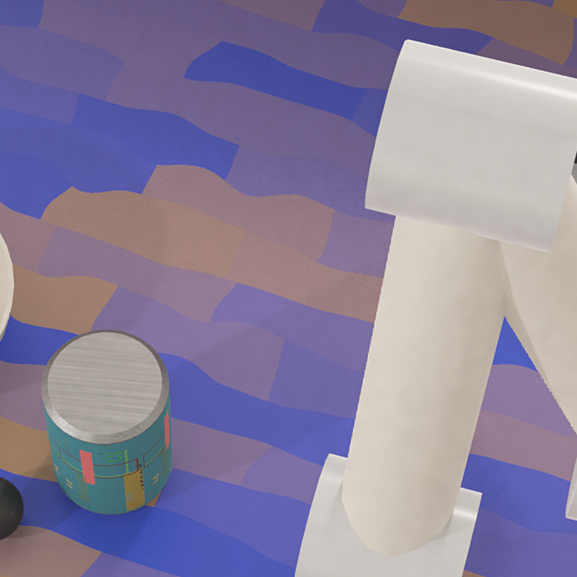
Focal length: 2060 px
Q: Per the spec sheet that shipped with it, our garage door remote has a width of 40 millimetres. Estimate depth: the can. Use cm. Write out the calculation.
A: Physical span ~ 7.2 cm
Opposite edges: (47, 430), (170, 413)
Span in the image = sqrt((170 - 47)**2 + (430 - 413)**2) = 124 px
Distance = focal length * physical span / span in the image = 2060 * 7.2 / 124 = 119.6 cm
